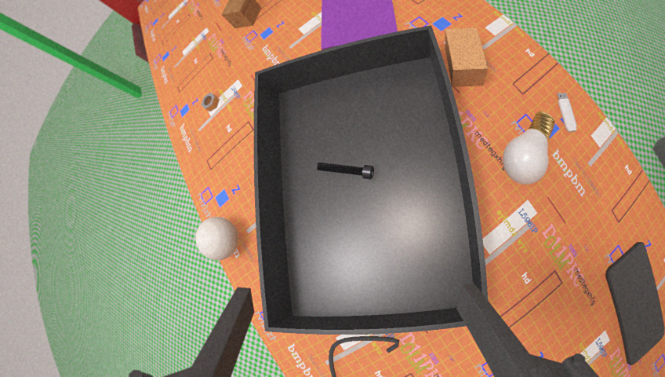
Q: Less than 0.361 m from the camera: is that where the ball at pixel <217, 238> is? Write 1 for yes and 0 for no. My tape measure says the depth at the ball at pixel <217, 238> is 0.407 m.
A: 0.
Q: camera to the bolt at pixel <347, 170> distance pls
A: That's 0.406 m.
